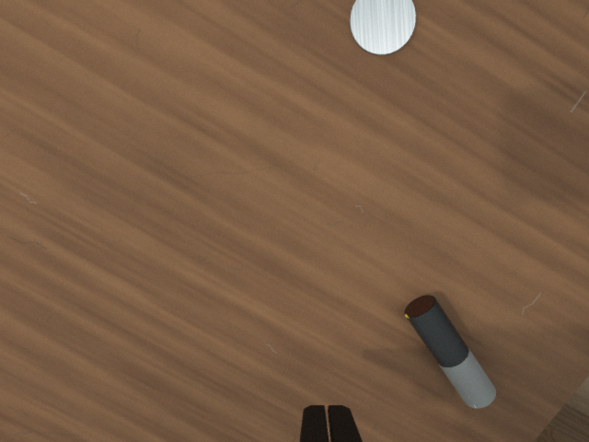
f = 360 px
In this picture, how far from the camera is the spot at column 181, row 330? 16 cm.
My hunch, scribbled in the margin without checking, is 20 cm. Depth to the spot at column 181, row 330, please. 16 cm.
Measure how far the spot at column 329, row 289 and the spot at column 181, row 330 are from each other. 7 cm.
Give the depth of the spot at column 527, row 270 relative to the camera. 15 cm.
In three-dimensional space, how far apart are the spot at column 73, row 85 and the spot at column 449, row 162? 15 cm.
